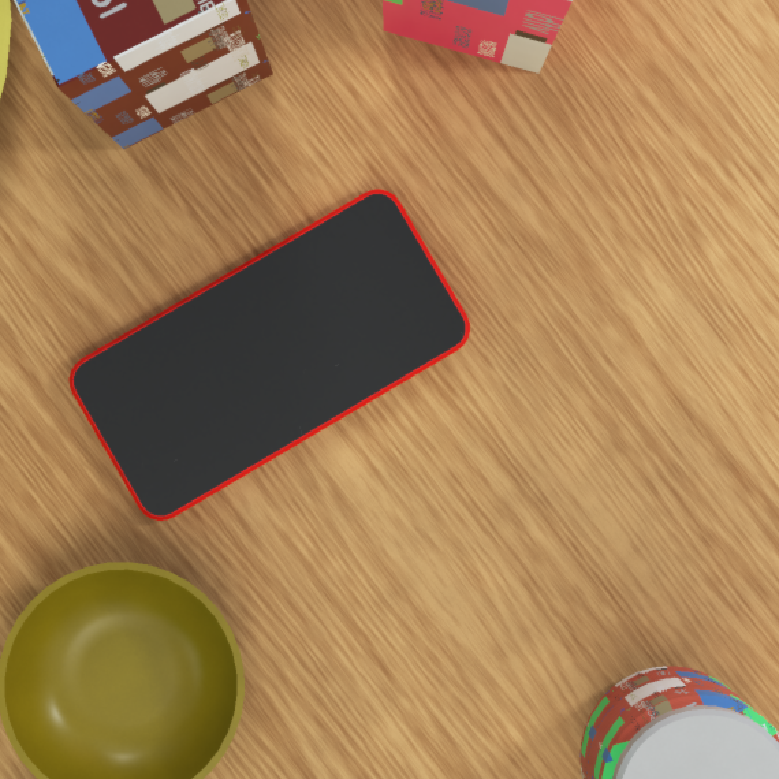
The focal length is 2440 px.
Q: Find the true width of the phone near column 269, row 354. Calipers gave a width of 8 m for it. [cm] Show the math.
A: 8 m can't be right, so I'll go by the picture.
Distance ≈ 101.3 cm
Edges: (223, 276), (315, 432)
Size in the image = √((315 - 223)² + (432 - 276)²) = 181 px
True size = distance · size in the image / focal length = 101.3 · 181 / 2440 = 7.5 cm
